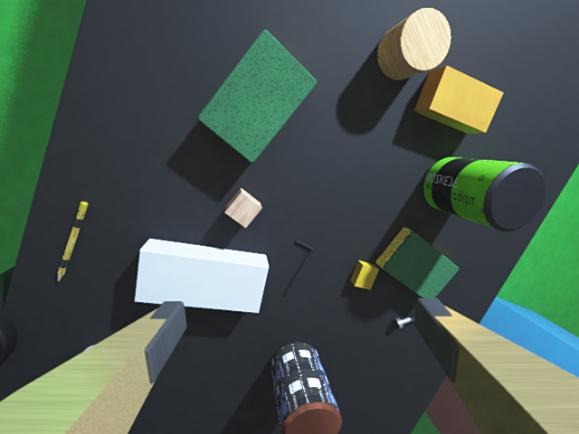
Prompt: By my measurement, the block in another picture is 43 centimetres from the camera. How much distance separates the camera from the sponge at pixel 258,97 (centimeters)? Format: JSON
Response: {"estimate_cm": 29.2}

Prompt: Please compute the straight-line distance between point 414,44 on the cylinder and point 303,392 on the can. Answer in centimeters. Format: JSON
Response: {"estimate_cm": 40.8}

